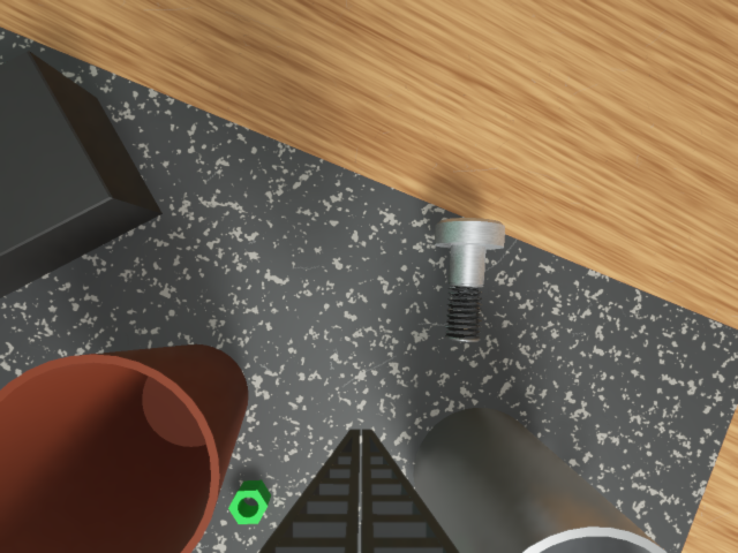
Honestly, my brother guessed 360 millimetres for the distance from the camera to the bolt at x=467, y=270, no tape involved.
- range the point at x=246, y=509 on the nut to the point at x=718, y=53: 414 millimetres
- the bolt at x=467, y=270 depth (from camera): 184 millimetres
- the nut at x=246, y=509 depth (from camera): 202 millimetres
